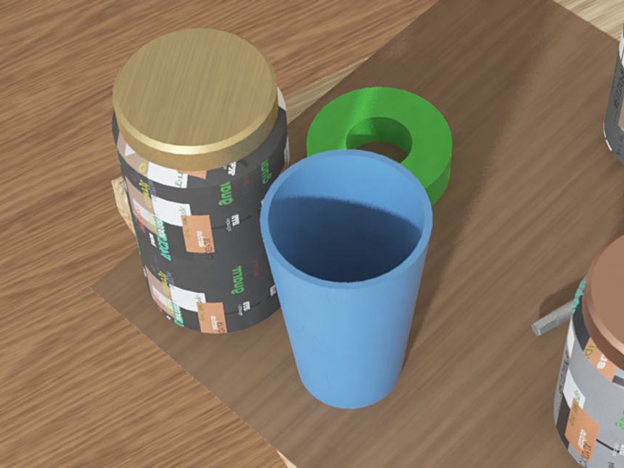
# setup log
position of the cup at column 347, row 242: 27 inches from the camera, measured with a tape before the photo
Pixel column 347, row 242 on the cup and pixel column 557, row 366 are 4.7 inches apart.
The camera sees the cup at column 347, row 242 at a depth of 27 inches.
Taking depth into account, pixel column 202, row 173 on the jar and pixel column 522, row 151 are 8.9 inches apart.
